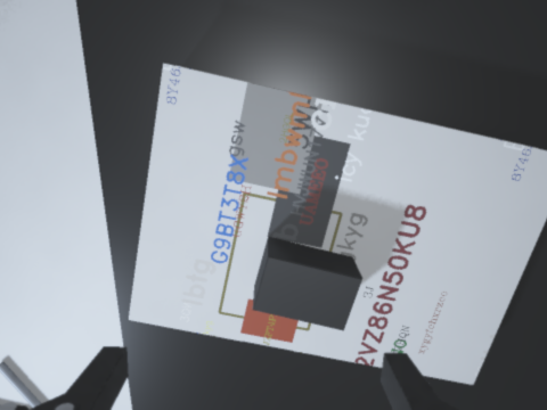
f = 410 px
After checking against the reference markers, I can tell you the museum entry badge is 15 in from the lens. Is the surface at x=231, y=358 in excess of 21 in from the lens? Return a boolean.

False

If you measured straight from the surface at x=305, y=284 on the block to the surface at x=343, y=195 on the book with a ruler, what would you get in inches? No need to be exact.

2 in.

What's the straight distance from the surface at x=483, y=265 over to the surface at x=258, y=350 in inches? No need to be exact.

6 in.

